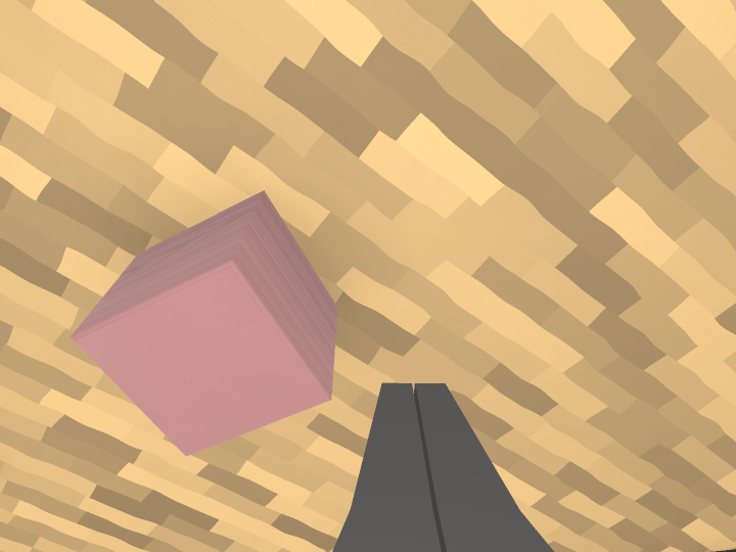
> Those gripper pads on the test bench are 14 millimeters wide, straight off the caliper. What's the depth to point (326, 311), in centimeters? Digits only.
17.5
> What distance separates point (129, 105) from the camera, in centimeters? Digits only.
15.4
